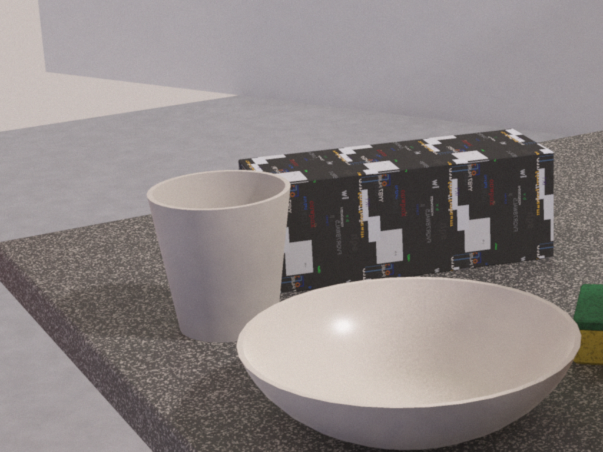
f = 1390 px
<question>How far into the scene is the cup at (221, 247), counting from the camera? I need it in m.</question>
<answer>around 0.791 m</answer>
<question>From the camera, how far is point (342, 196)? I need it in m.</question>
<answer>around 0.883 m</answer>
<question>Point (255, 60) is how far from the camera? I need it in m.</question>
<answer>around 5.439 m</answer>
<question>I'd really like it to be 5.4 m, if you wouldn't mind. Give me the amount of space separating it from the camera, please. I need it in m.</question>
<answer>around 5.439 m</answer>
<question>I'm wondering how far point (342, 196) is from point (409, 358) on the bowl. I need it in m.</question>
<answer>around 0.157 m</answer>
